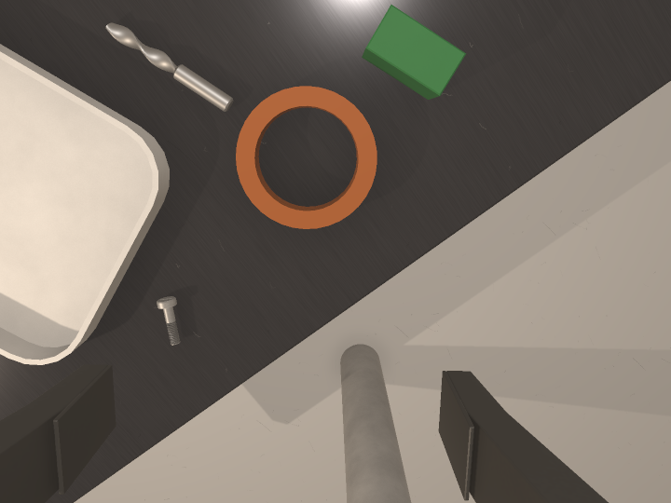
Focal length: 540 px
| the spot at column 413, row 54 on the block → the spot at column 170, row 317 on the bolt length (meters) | 0.271 |
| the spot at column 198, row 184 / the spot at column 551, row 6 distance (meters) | 0.297 |
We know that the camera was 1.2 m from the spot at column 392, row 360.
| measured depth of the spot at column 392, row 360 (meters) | 1.2 |
